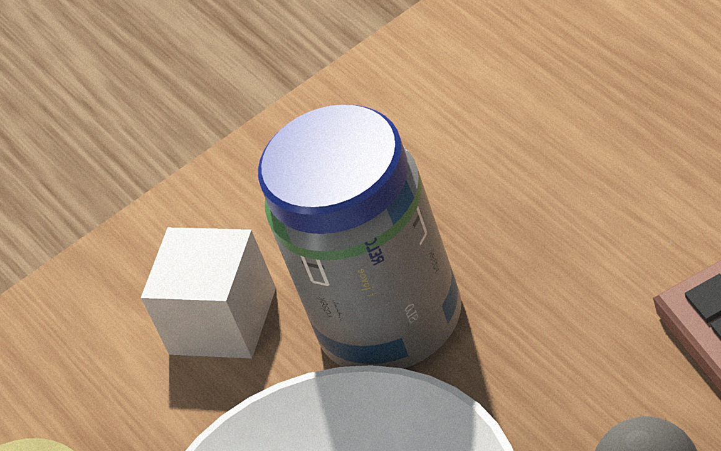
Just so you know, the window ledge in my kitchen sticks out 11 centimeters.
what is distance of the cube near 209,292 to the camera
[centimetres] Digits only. 95.6
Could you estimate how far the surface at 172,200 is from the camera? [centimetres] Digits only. 105
